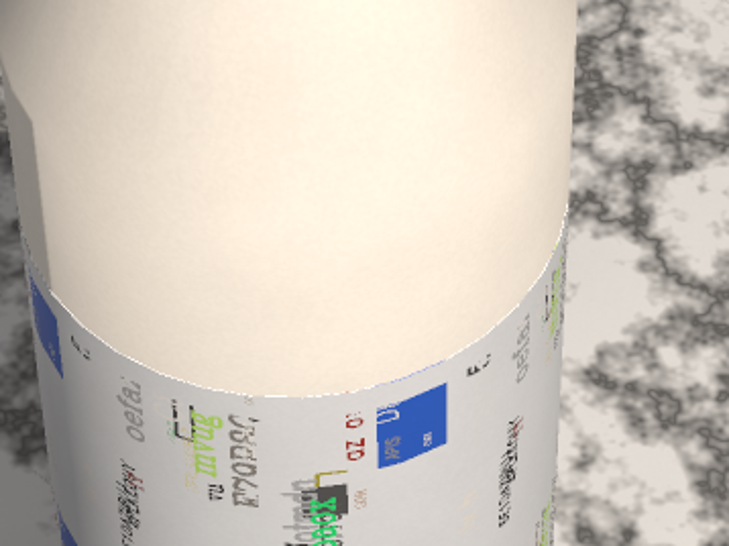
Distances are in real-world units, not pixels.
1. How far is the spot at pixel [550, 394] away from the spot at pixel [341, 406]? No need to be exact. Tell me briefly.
Looks like 5 centimeters.
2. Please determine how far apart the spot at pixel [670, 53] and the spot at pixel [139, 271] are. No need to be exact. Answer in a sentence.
It comes to 27 centimeters.
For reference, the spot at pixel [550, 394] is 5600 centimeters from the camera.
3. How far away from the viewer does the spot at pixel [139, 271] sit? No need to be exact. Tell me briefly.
Roughly 52 centimeters.
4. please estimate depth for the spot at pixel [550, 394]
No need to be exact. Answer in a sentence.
Roughly 58 centimeters. The 5600 centimeters figure must have the wrong number or unit.
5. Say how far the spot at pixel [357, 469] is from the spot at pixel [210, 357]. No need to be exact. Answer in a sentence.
That's roughly 3 centimeters.
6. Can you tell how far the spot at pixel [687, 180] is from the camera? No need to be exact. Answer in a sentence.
I'd say 75 centimeters.
